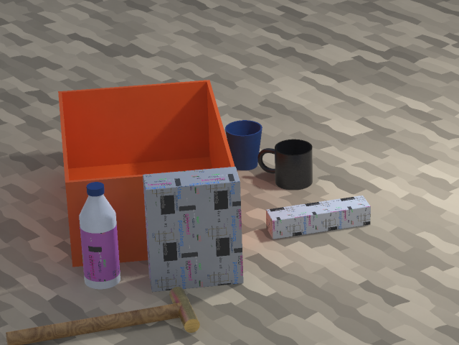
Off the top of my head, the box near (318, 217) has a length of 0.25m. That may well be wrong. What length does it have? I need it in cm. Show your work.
Depth ≈ 298.1 cm
Edges: (266, 224), (370, 209)
Span in the image = √((370 − 266)² + (224 − 209)²) = 105 px
Focal length ≈ 1600 px
Actual span = depth × span in the image / focal length = 298.1 × 105 / 1600 = 19.6 cm
